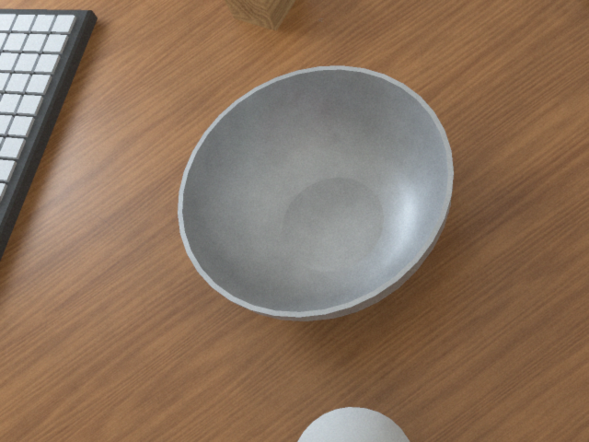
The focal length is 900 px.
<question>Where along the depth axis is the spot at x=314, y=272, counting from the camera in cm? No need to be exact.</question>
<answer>56 cm</answer>
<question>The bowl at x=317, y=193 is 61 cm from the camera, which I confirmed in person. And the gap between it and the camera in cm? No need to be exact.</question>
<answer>61 cm</answer>
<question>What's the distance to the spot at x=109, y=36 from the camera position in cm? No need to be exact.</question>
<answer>74 cm</answer>
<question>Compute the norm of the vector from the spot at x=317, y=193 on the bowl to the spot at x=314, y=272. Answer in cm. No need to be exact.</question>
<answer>6 cm</answer>
